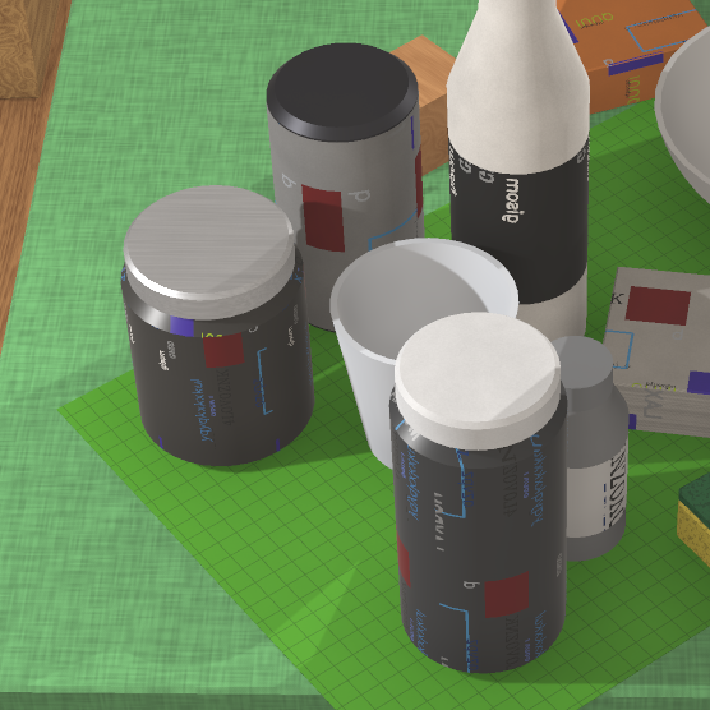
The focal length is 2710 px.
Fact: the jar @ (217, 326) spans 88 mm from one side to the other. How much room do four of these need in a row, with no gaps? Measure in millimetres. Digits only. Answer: 352
